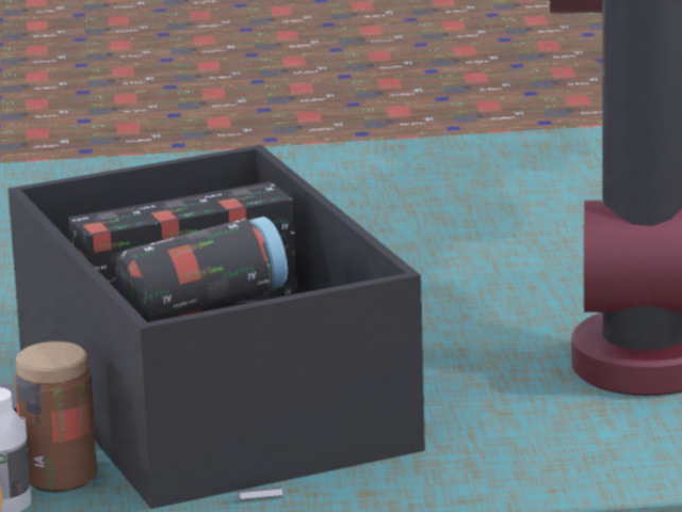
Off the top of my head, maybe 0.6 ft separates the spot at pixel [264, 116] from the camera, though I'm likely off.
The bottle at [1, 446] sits 8.5 ft from the camera.
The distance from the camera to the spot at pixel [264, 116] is 18.1 ft.
